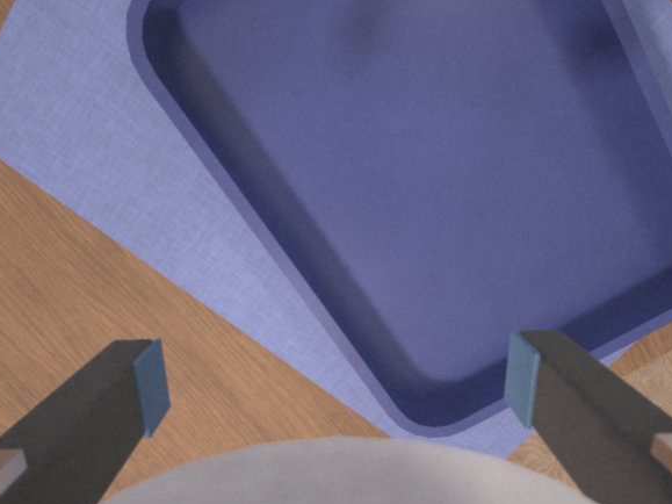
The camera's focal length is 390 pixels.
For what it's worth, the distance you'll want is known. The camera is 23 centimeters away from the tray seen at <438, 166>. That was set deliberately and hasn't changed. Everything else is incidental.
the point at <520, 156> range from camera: 22.8 centimeters
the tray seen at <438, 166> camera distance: 23 centimeters
